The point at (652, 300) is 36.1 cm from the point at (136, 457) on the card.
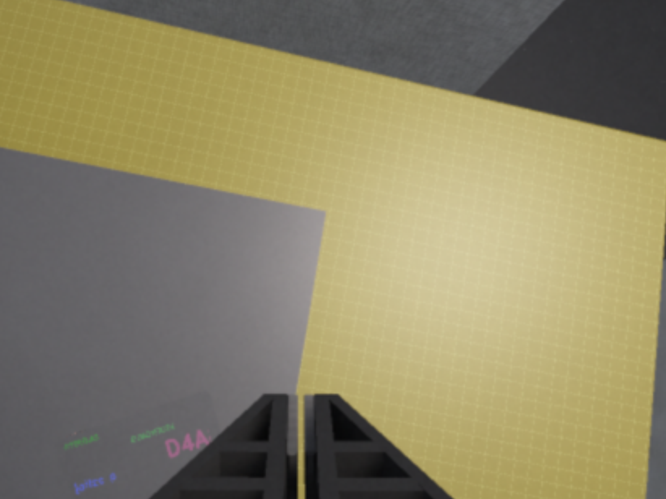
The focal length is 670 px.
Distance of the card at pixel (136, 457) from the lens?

40.4 cm.

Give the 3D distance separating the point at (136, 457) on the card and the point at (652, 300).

36.1 cm.

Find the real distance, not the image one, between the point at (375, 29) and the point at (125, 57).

53.1 cm.

